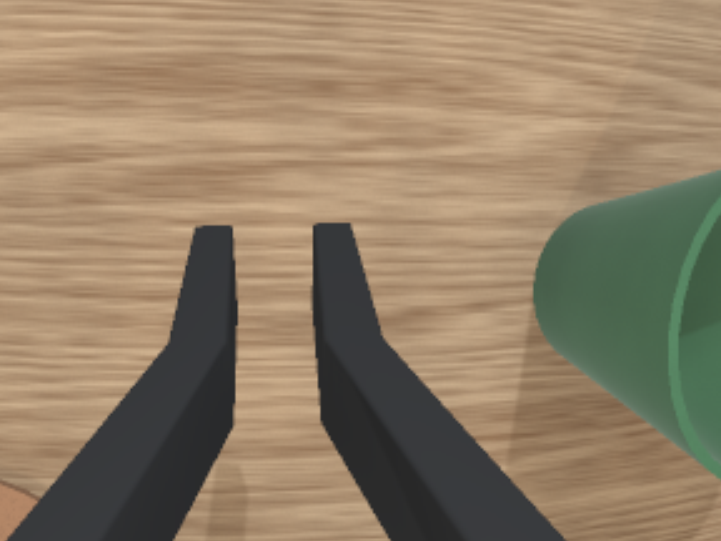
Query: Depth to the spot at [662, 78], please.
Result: 285 mm
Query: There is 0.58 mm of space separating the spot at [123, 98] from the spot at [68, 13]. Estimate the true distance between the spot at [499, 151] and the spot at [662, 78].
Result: 77 mm
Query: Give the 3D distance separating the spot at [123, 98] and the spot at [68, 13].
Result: It looks closer to 35 mm, so I'd double-check that 0.58 mm.
